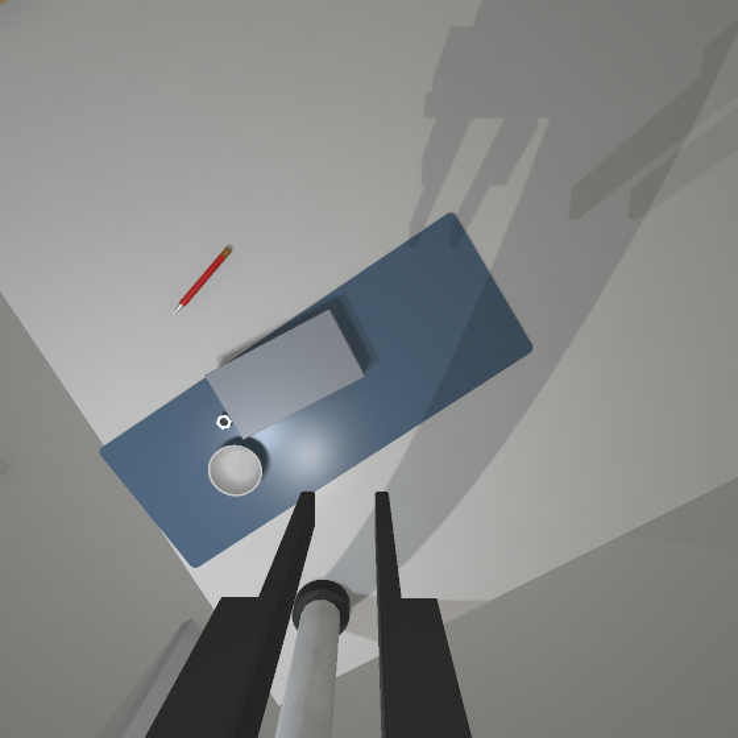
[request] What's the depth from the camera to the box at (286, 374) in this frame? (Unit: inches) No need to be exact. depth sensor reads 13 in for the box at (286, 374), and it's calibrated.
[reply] 13
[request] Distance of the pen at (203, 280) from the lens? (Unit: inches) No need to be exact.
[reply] 13
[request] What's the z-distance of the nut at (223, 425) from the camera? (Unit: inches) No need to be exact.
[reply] 14
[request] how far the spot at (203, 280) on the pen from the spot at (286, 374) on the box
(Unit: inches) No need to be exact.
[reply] 5
